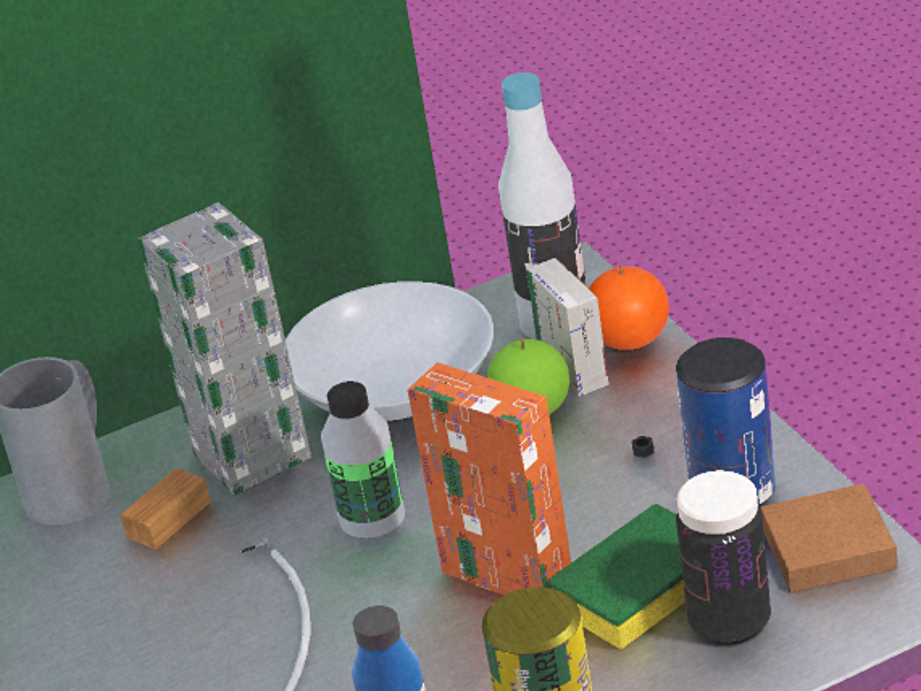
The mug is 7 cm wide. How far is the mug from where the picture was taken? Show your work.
True size ≈ 7.0 cm (your figure)
Endpoints: (7, 454), (95, 427)
Apparent size = √((95 − 7)² + (454 − 427)²) = 92 px
Focal length ≈ 2630 px
Distance = focal length × true size ÷ apparent size = 2630 × 7.0 ÷ 92 = 200.1 cm
